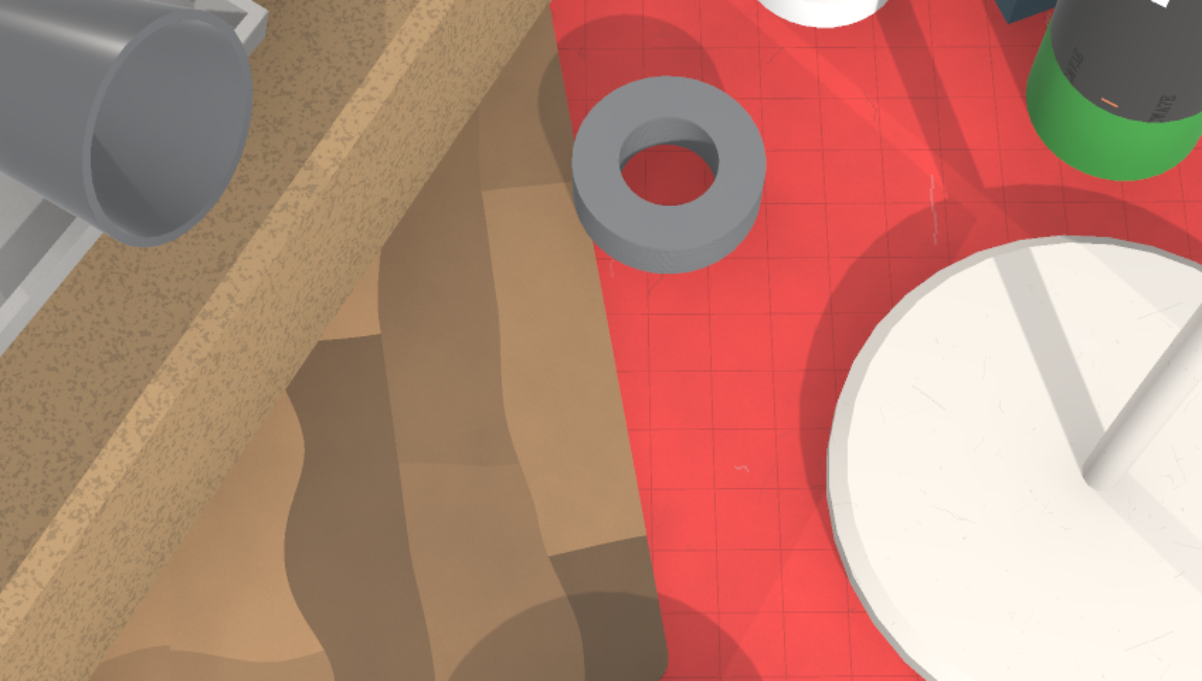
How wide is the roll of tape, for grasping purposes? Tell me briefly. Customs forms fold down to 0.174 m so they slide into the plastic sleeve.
Just about 0.061 m.

